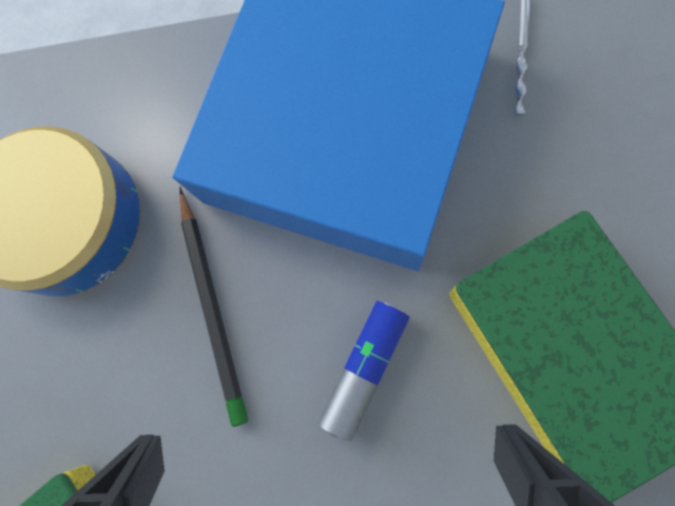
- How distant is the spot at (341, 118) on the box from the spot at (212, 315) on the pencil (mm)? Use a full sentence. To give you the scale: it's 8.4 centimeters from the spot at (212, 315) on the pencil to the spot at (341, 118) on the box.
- The spot at (212, 315) on the pencil and the spot at (341, 118) on the box are 84 mm apart.
